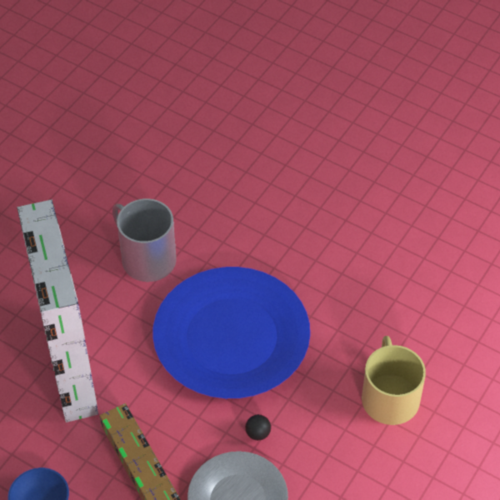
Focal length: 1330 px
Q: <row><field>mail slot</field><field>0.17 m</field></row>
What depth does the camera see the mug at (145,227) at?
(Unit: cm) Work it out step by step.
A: True size ≈ 8.8 cm
Edge pixels: (120, 245), (173, 235)
Size in the image = √((173 - 120)² + (245 - 235)²) = 54 px
Depth = focal length × true size / size in the image = 1330 × 8.8 / 54 = 216.7 cm
